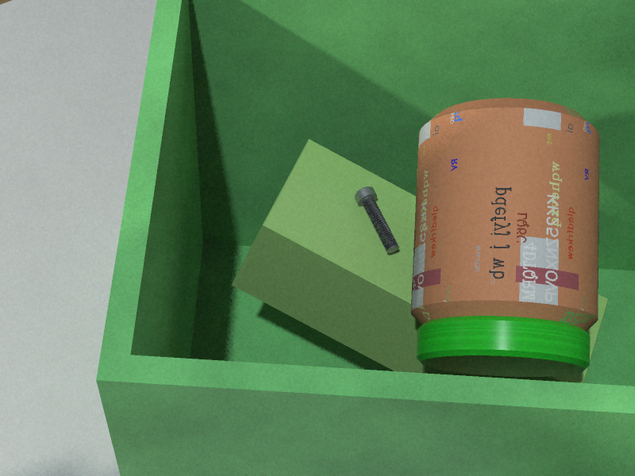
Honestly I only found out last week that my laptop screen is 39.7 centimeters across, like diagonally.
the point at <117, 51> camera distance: 74.7 centimeters
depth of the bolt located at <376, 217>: 51 centimeters
